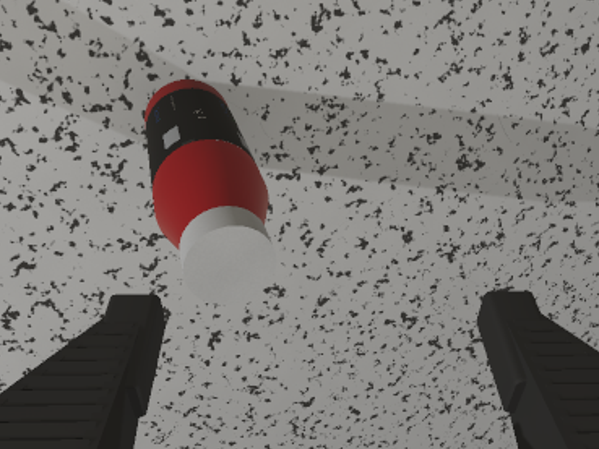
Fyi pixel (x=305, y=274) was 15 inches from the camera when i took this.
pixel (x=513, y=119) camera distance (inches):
14.3
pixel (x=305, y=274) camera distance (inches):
15
